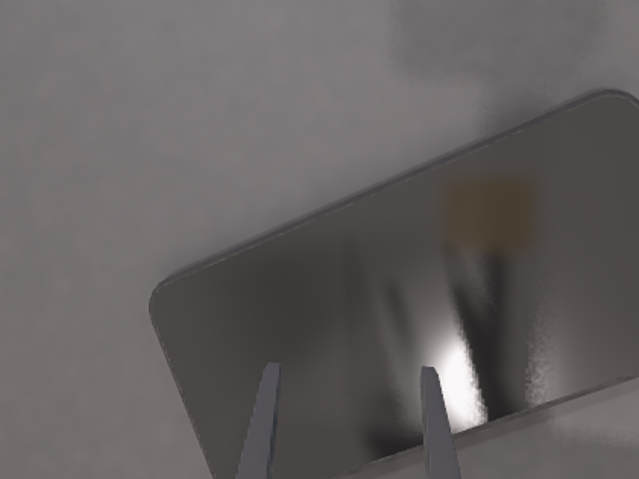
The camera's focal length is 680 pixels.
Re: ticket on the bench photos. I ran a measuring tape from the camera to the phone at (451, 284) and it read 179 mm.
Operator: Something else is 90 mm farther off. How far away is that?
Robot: 269 mm
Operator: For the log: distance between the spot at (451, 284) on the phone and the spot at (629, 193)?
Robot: roughly 50 mm
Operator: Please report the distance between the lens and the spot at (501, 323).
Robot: roughly 176 mm
